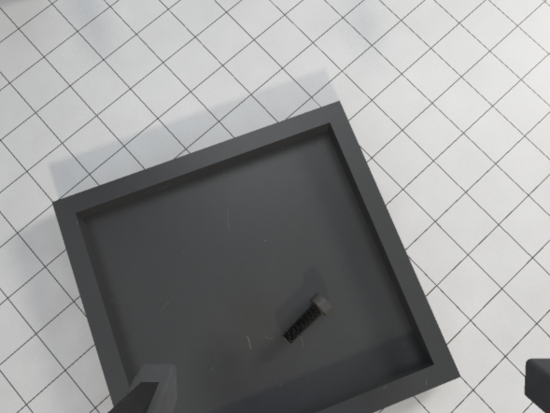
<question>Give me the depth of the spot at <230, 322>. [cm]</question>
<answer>20.9 centimeters</answer>
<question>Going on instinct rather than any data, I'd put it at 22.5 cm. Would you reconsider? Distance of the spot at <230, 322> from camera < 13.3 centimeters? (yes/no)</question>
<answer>no</answer>
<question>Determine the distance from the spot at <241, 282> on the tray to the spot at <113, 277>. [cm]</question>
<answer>5.2 centimeters</answer>
